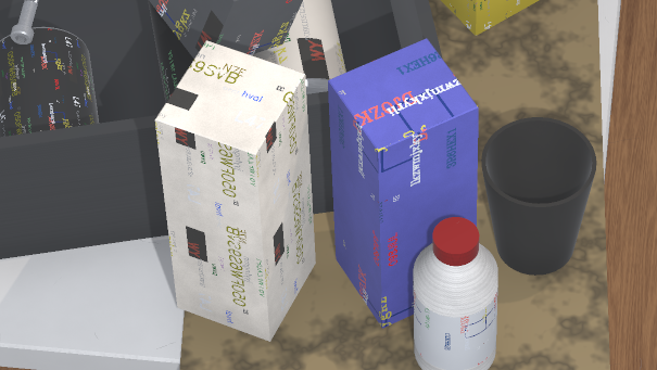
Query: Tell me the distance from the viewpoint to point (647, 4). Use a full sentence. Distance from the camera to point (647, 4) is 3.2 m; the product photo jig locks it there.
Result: Along the camera's viewing axis, point (647, 4) is 3.2 m out.
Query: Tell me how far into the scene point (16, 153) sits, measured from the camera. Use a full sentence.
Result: Point (16, 153) has a depth from the camera of 1.92 m.
